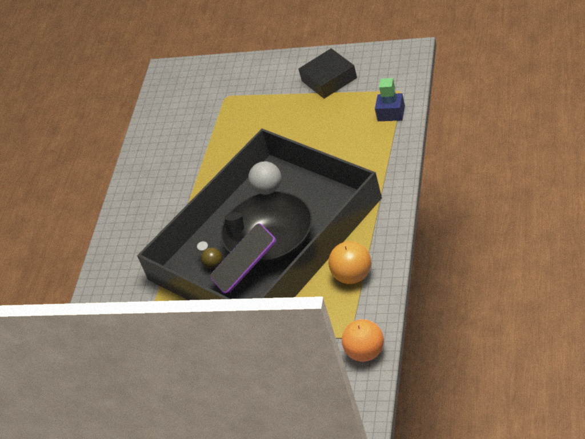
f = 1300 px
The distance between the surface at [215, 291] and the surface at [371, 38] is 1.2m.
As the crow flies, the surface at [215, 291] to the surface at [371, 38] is 1.2m.
